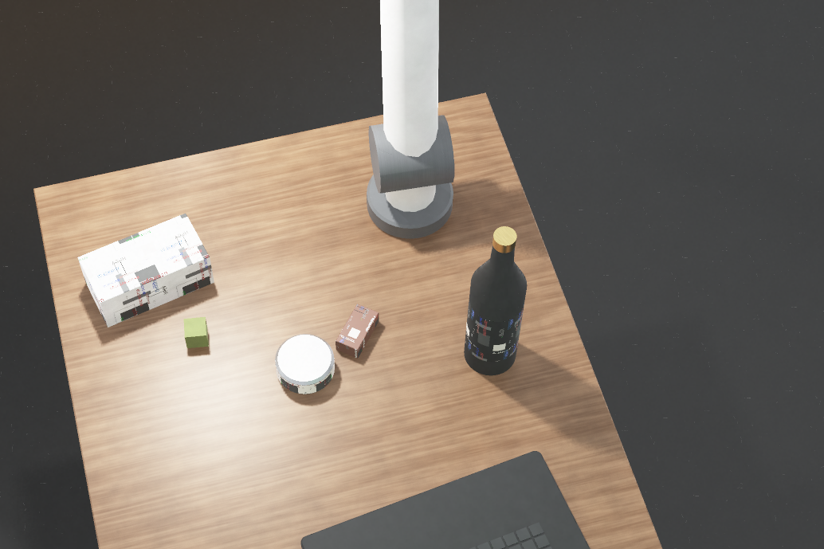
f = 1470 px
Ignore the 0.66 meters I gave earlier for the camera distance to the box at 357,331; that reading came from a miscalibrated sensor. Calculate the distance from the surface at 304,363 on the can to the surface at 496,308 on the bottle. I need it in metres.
Roughly 0.3 meters.

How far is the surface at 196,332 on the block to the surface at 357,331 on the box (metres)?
Roughly 0.23 meters.

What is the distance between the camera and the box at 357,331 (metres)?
Roughly 2.15 meters.

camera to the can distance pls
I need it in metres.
Roughly 2.11 meters.

